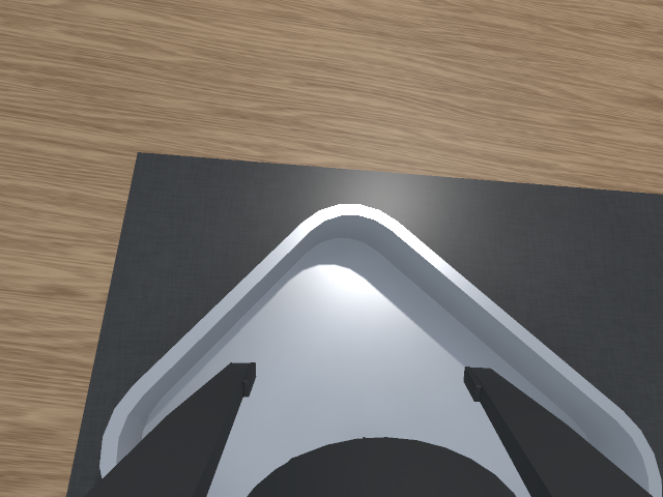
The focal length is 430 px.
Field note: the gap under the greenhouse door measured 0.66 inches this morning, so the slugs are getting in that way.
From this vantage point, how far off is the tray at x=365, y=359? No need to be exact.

about 10 inches

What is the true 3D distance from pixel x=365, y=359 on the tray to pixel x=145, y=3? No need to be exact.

about 12 inches

